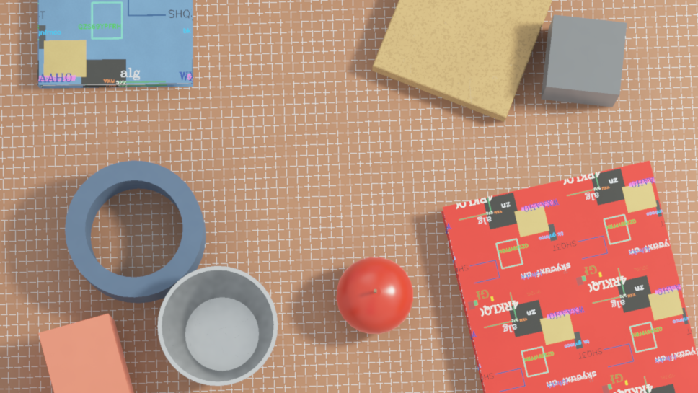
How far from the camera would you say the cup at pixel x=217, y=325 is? 216 centimetres.
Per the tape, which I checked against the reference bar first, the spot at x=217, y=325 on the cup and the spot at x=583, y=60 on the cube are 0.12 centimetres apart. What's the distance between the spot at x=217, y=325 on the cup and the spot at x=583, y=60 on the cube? Roughly 35 centimetres. The 0.12 centimetres figure must have the wrong number or unit.
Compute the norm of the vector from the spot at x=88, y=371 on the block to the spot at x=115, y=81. 24 centimetres.
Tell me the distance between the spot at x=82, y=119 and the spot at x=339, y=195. 21 centimetres.
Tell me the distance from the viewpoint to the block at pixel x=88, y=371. 210 centimetres.
